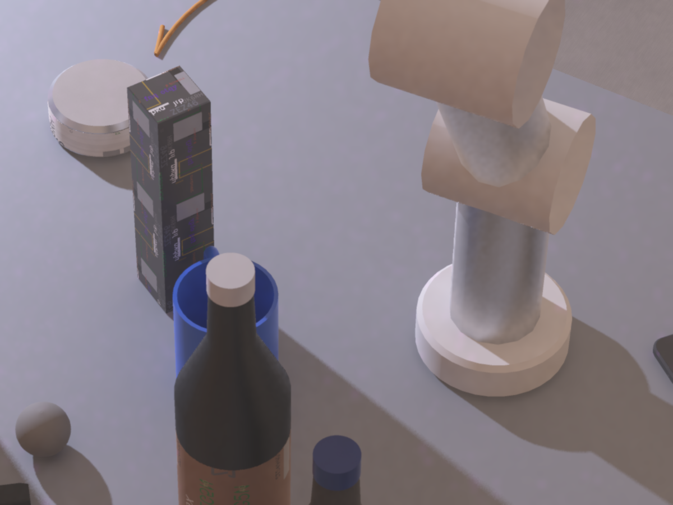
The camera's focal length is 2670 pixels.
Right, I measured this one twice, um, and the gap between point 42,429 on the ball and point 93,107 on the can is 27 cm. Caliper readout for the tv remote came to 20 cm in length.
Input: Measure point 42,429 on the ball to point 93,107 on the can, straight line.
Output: 27 cm
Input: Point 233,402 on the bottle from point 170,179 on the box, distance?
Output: About 23 cm
